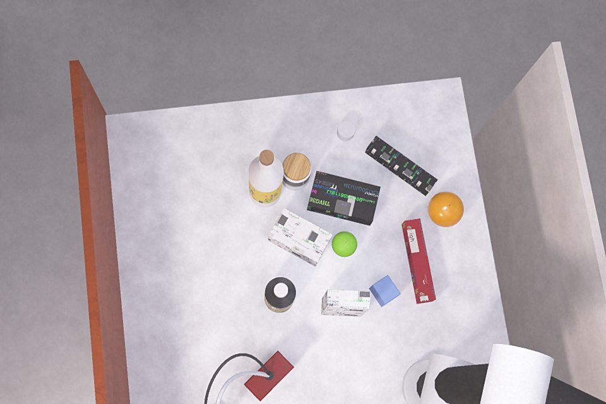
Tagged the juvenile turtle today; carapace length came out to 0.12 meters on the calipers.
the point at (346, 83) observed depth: 2.9 meters
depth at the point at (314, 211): 2.1 meters
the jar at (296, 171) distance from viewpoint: 2 meters
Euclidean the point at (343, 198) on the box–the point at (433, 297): 0.3 meters
